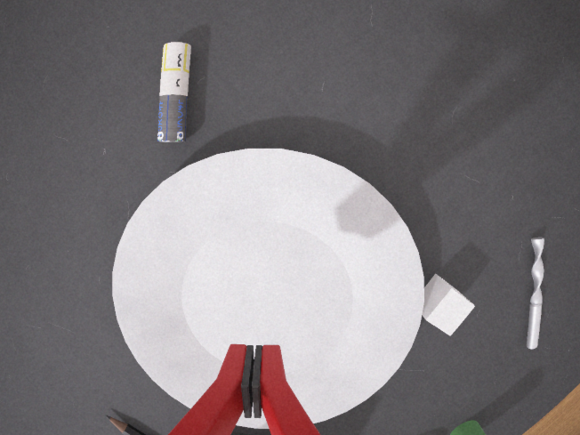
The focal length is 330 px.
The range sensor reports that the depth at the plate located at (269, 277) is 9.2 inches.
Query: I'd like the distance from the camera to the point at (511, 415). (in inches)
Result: 11.3 inches
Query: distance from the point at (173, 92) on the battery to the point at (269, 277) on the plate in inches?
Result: 5.6 inches
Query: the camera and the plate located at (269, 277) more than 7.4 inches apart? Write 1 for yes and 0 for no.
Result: 1
